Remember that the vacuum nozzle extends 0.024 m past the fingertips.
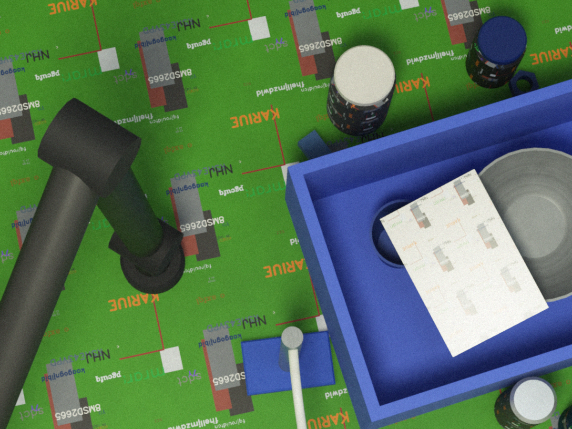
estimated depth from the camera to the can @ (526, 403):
1.86 m
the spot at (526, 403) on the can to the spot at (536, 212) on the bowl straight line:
0.24 m
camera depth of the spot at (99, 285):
2.02 m
